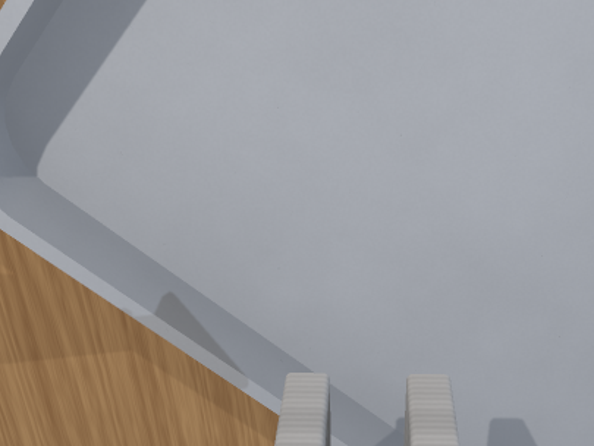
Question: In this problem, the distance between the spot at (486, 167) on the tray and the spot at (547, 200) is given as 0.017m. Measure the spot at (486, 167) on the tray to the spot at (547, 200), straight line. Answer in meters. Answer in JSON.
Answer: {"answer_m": 0.017}

